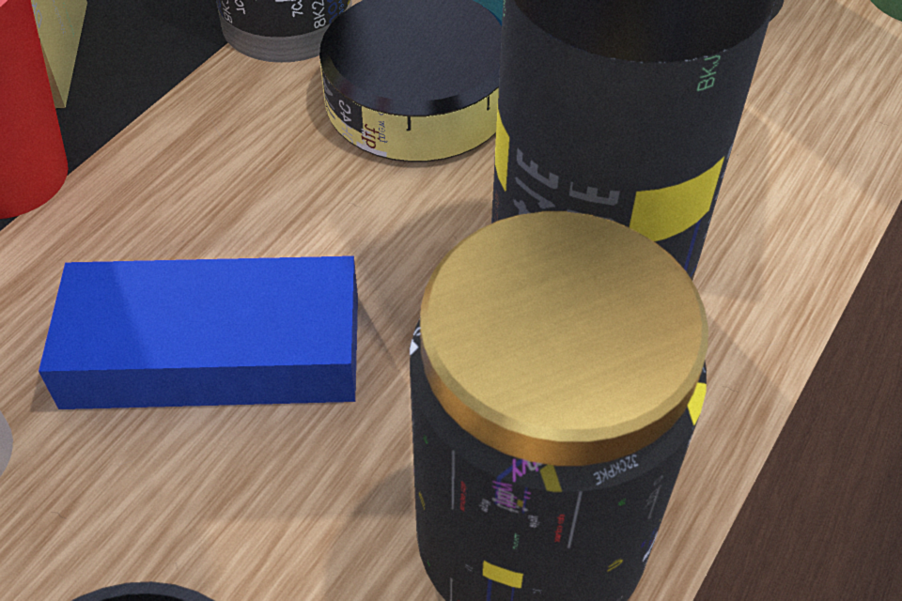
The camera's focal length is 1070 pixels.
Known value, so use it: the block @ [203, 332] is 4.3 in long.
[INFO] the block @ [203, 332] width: 2.2 in
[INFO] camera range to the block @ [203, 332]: 14.9 in
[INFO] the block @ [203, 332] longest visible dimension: 4.3 in
